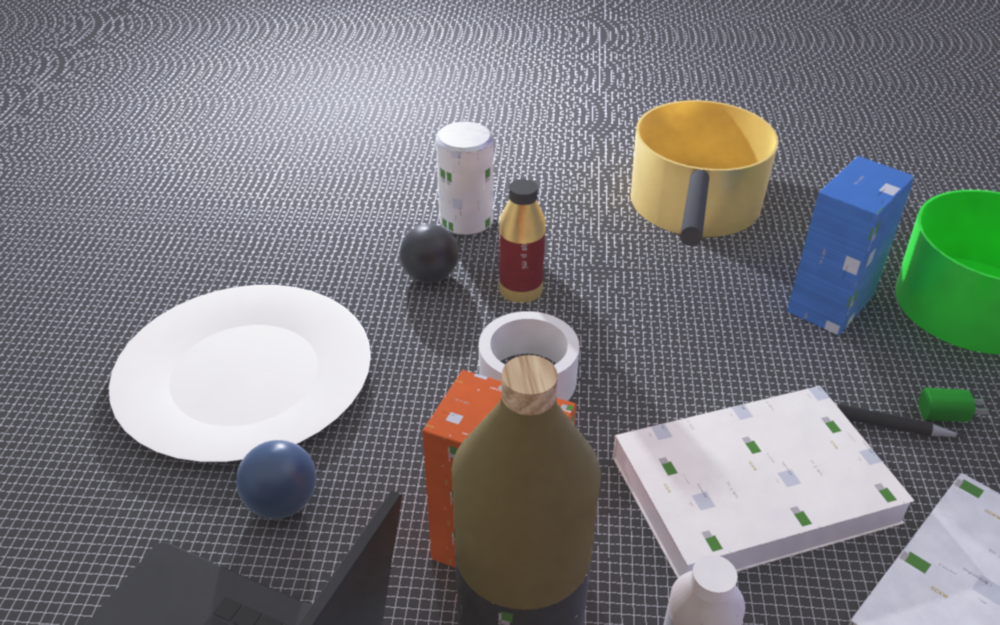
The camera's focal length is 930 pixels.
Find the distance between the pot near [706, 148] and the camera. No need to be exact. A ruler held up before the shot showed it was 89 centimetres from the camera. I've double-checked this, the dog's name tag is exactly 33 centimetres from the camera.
89 centimetres

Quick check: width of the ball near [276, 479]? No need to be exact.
5 centimetres

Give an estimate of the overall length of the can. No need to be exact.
10 centimetres

